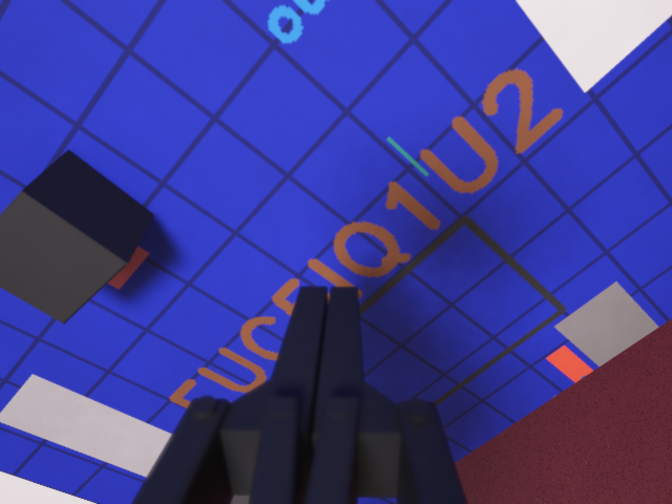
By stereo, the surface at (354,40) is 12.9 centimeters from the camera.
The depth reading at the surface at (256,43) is 12.8 centimeters.
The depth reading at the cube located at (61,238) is 12.3 centimeters.
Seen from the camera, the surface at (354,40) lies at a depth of 12.9 centimeters.
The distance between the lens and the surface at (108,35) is 12.5 centimeters.
